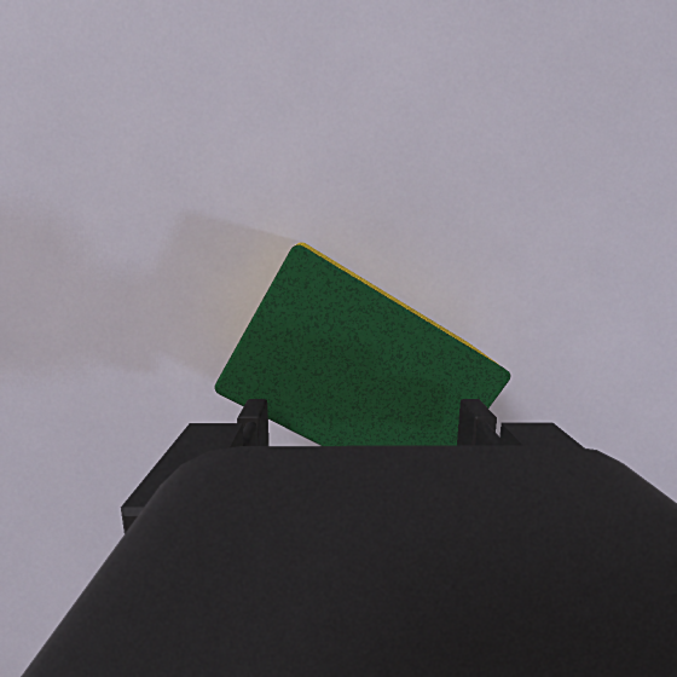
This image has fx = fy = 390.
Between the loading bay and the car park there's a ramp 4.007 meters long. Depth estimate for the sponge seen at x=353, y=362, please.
0.131 meters
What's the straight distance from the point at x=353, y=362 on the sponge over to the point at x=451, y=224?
0.074 meters
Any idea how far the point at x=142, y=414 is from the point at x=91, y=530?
0.067 meters
